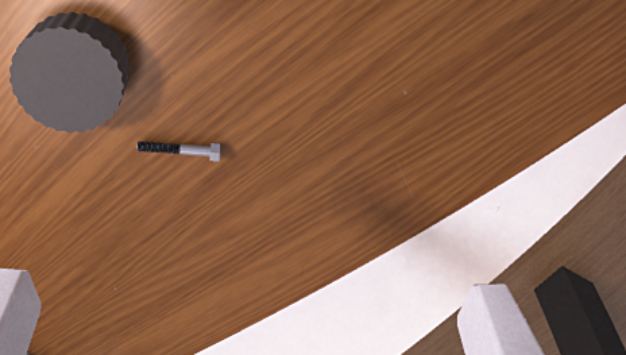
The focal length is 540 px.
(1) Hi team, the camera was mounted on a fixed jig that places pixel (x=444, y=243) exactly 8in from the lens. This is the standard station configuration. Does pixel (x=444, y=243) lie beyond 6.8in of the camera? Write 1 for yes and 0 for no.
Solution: 1
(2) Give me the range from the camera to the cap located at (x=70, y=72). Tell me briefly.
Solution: The depth is 5.1in.
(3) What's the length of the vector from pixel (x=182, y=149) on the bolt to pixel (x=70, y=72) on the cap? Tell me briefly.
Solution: It comes to 1.7in.
